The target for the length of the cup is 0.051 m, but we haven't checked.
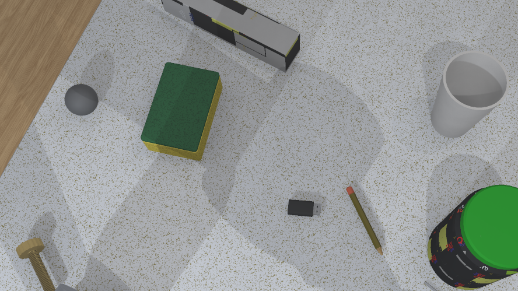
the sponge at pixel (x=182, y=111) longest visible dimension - 0.112 m.
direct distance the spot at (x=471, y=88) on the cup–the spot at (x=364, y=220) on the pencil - 0.208 m.
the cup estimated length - 0.109 m.
